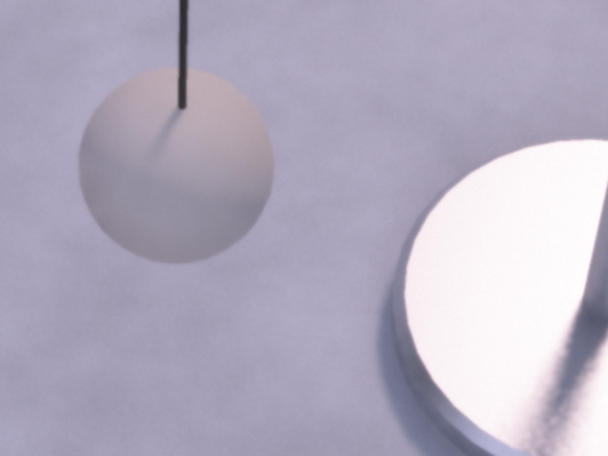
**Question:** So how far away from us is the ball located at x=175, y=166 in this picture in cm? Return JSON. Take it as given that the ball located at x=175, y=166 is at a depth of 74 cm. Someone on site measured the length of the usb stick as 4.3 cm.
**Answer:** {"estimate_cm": 74}

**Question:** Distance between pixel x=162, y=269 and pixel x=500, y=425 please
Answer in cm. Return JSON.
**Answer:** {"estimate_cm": 12.1}

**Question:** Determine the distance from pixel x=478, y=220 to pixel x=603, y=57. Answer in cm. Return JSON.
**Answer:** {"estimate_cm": 9.2}

